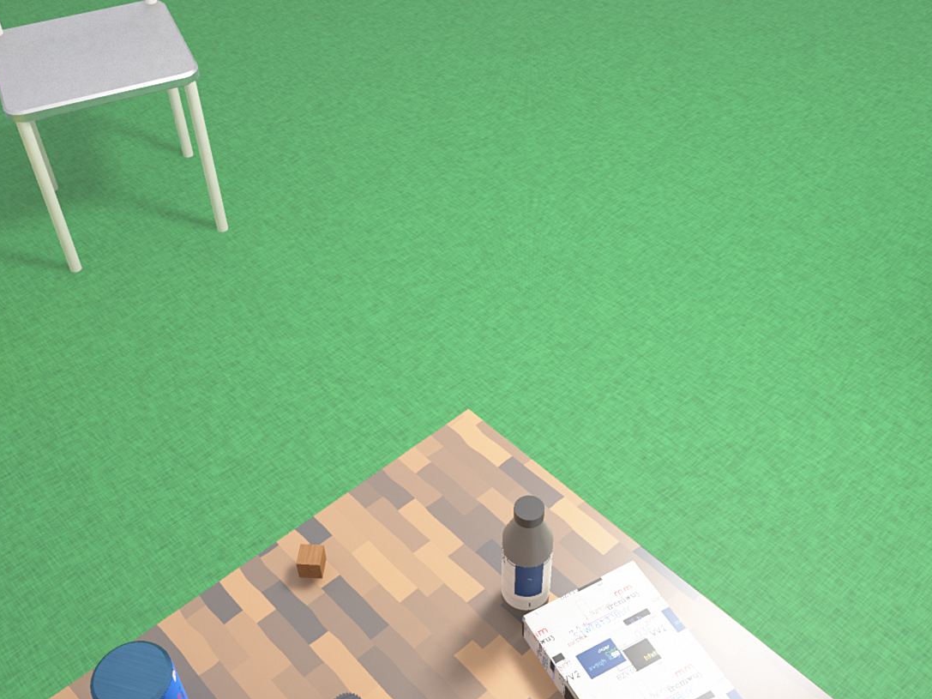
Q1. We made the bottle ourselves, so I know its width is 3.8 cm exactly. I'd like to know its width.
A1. 3.8 cm.

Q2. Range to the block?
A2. Around 86.8 cm.

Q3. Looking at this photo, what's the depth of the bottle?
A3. Around 78.9 cm.

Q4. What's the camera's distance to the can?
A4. Around 72 cm.

